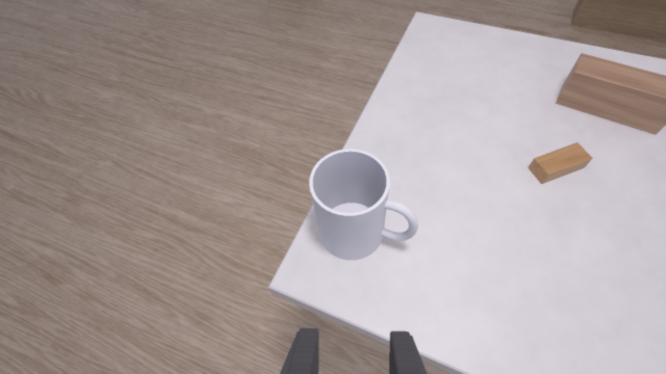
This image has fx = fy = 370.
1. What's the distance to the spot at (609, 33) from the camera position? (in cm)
About 193.5 cm
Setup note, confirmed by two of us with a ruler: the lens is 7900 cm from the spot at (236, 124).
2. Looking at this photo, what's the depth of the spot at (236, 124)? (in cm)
That 7900 cm doesn't fit this picture. I'd estimate 173.9 cm.
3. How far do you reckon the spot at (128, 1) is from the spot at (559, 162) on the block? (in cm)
About 272.3 cm
